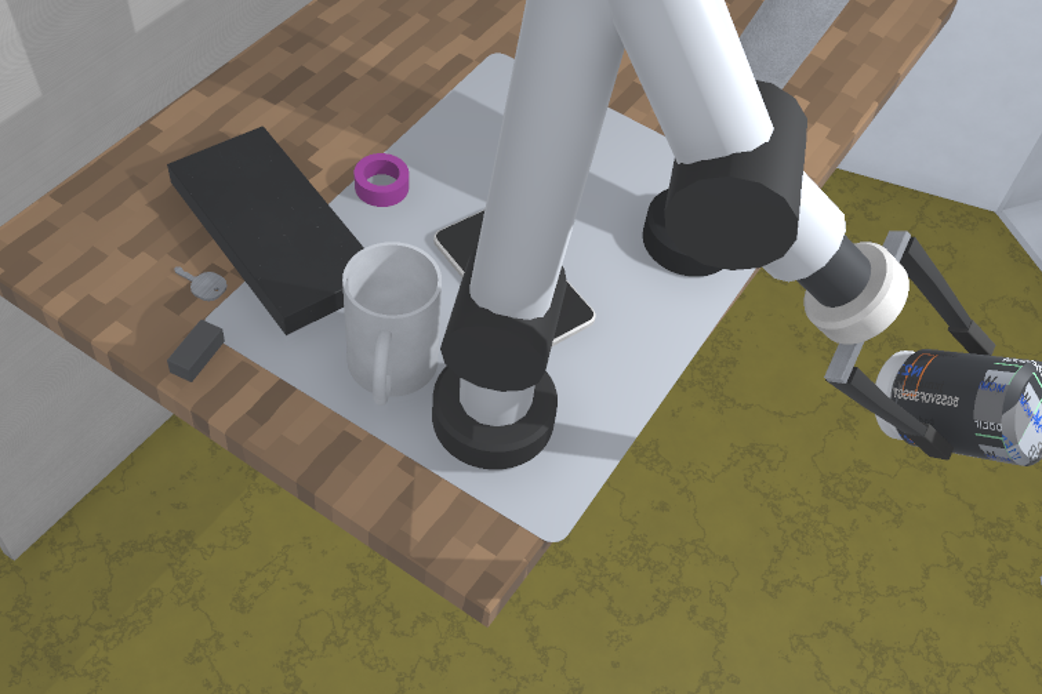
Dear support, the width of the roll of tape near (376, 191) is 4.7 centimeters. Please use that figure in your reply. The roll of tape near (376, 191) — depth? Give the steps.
Physical size ≈ 4.7 cm (as stated)
Opposite edges: (355, 180), (407, 180)
Size in pixels = 407 − 355 = 52 px
Focal length ≈ 1220 px
Depth = focal length × physical size ÷ size in pixels = 1220 × 4.7 ÷ 52 = 110.3 cm
